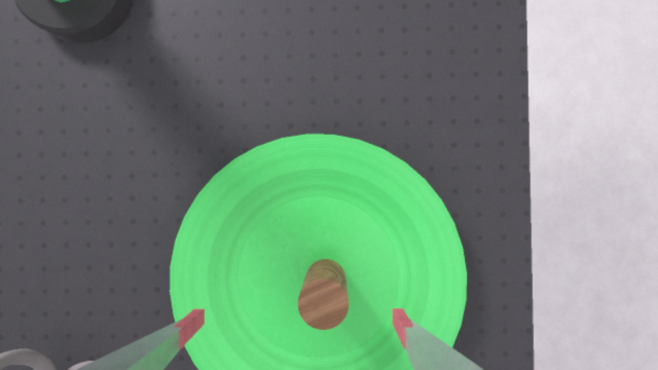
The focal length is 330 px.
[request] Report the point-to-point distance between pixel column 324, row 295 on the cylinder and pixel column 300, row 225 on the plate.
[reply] About 7 cm
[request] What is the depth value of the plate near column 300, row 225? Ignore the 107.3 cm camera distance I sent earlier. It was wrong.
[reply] About 26.5 cm
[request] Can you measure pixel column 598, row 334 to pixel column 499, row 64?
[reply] About 119.3 cm
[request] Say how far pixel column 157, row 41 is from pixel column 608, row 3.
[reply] About 134.9 cm
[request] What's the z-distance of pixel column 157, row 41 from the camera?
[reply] About 27.1 cm
